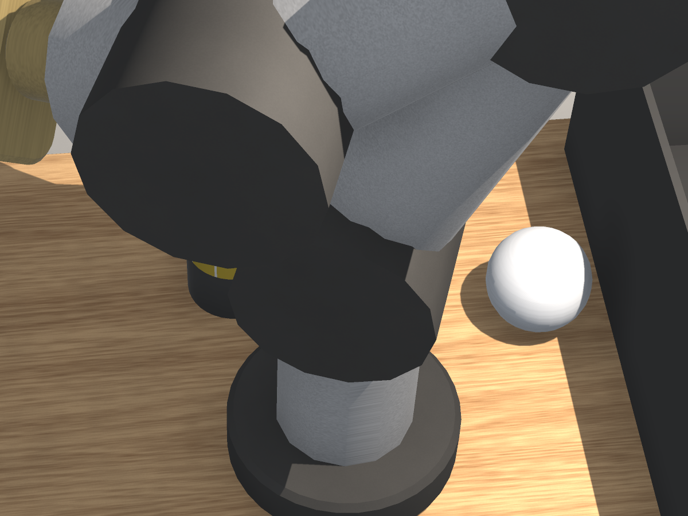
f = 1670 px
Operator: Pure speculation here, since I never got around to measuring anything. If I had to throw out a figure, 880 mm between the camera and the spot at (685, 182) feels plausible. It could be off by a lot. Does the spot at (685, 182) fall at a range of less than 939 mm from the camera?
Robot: No
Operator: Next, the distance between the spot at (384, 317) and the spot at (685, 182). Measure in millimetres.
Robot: roughly 409 mm
